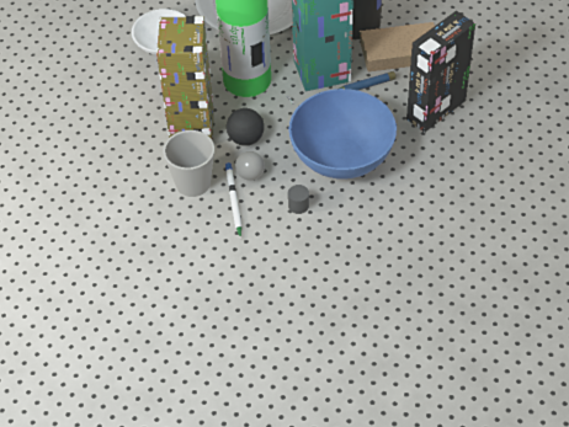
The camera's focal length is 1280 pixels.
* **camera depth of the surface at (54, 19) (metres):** 2.1
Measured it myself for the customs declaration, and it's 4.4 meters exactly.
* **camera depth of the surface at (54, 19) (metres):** 4.4
